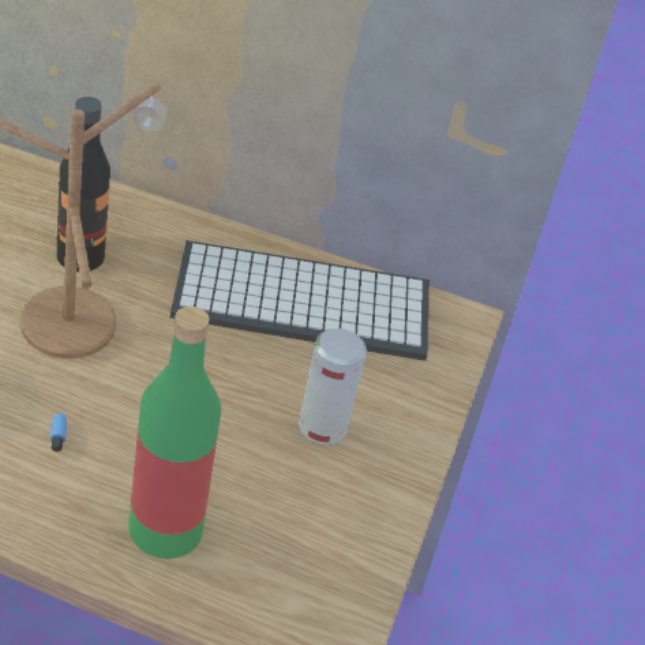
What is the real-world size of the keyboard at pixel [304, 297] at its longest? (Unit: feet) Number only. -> 1
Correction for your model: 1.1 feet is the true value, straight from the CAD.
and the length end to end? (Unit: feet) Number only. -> 1.1
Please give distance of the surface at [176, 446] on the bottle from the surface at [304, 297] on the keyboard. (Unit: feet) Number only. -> 1.6
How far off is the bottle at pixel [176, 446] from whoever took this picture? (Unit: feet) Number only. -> 4.8
